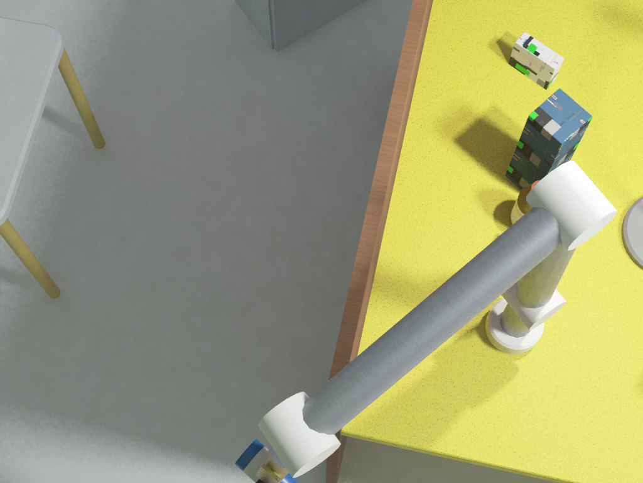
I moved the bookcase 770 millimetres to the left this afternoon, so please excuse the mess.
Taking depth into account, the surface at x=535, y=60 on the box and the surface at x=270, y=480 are 868 millimetres apart.
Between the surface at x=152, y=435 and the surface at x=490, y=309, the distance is 906 millimetres.
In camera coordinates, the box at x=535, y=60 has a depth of 1739 millimetres.
